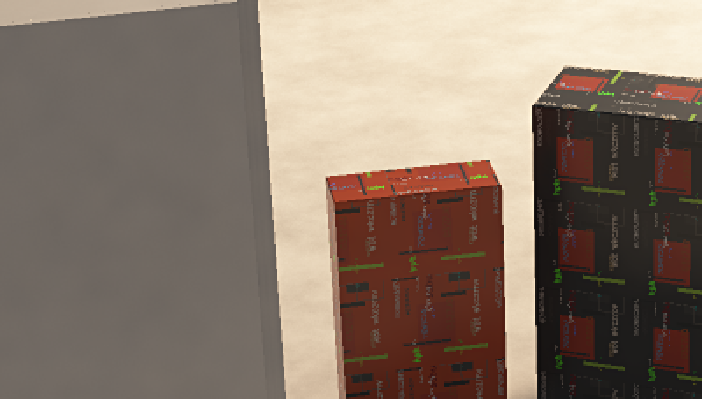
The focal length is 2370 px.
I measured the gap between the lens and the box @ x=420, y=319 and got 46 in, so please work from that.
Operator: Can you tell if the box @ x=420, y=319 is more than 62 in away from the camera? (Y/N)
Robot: N
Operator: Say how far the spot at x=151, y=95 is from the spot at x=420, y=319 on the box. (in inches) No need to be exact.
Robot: 17 in
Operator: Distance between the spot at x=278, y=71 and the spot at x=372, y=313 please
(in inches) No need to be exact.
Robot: 23 in
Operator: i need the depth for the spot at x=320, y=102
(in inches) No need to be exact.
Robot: 65 in
